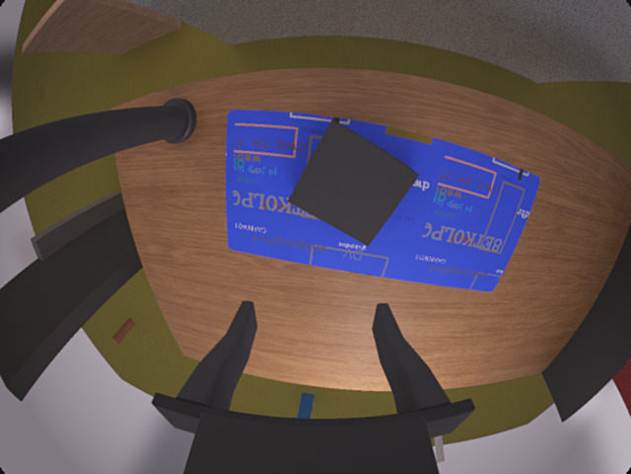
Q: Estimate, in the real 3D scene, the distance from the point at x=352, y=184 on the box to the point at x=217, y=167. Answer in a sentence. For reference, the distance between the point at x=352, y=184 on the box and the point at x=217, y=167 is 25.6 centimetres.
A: In the real scene, the point at x=352, y=184 on the box and the point at x=217, y=167 are separated by 25.6 centimetres, point to point.
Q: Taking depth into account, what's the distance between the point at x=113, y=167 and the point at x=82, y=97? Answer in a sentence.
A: From the point at x=113, y=167 to the point at x=82, y=97 it is 71.2 centimetres.
